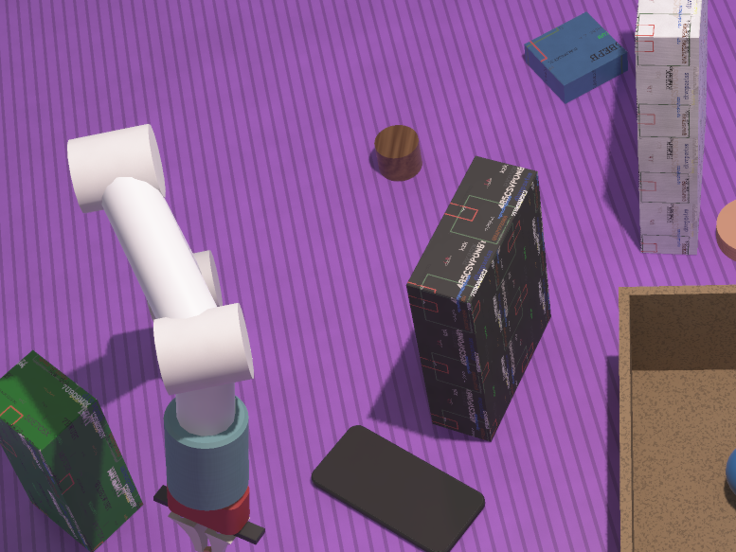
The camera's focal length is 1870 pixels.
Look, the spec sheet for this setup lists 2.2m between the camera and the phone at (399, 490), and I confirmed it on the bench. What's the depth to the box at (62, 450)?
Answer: The camera is 2.07m from the box at (62, 450).
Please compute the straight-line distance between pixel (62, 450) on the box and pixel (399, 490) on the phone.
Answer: Straight line: 0.4m.
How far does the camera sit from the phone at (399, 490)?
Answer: That's given as 2.2m.
